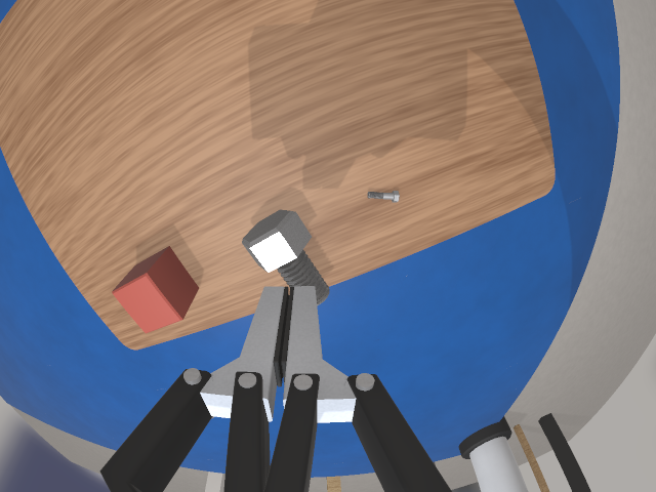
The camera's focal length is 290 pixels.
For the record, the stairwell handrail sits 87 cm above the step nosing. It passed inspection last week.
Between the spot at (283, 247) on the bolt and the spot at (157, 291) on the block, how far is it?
7.9 cm

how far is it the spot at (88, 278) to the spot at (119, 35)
18.4 cm

